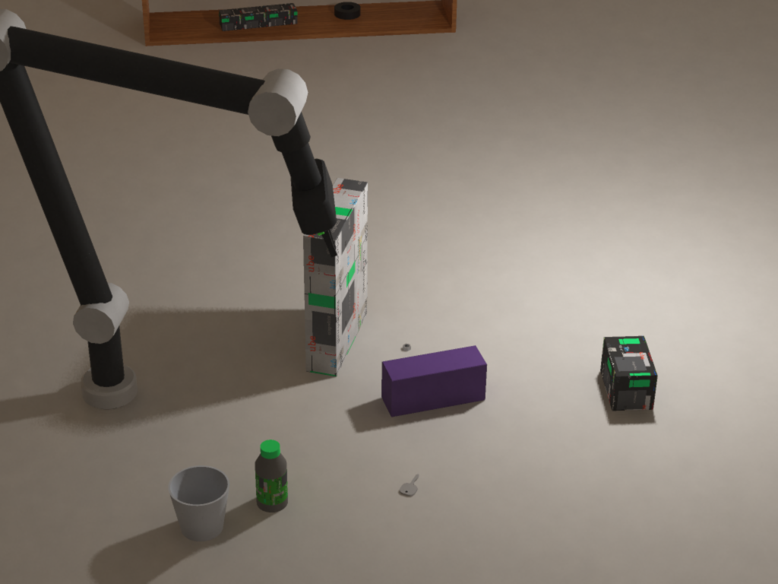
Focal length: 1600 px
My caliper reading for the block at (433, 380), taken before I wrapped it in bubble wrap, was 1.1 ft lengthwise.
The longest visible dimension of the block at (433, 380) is 1.1 ft.
